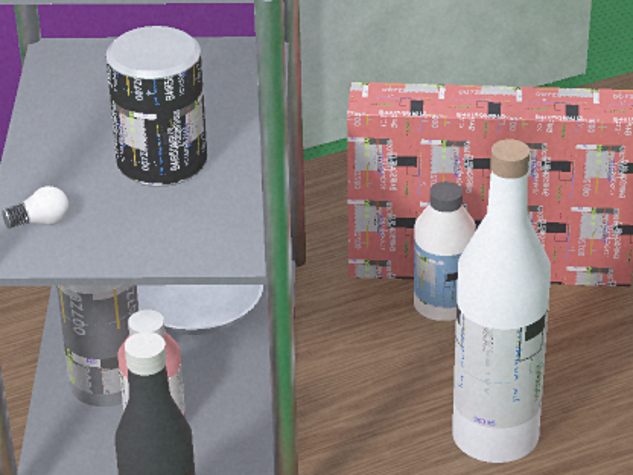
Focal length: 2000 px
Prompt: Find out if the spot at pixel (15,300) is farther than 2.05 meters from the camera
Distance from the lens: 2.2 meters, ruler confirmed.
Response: yes

